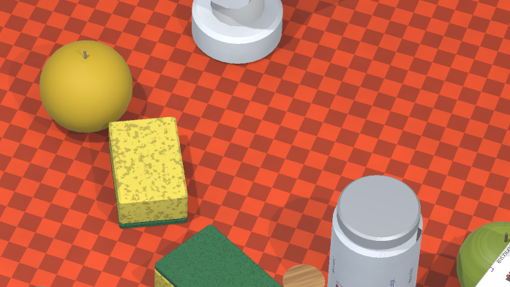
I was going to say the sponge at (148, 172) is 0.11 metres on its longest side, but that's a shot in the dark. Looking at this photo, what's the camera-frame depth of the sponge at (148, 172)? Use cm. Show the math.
Real size ≈ 9.6 cm
Opposite edges: (141, 119), (155, 225)
Size in the image = sqrt((155 - 141)^2 + (225 - 119)^2) = 107 px
Focal length ≈ 2680 px
Depth = focal length * real size / size in the image = 2680 * 9.6 / 107 = 240.4 cm
